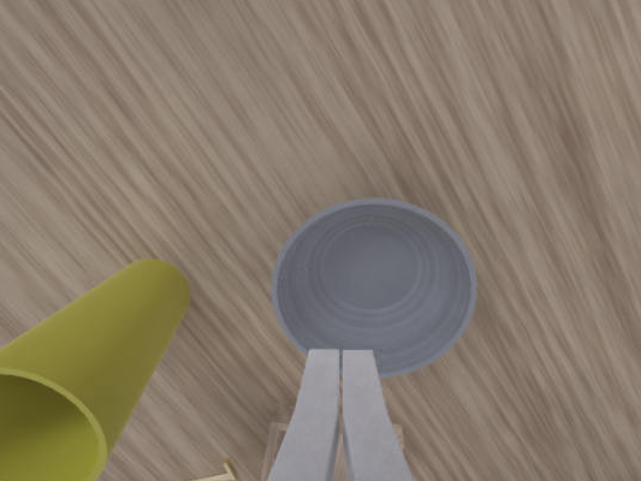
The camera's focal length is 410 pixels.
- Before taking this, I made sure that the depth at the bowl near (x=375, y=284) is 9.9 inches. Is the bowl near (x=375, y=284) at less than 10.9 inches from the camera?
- yep
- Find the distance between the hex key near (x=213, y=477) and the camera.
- 12.9 inches
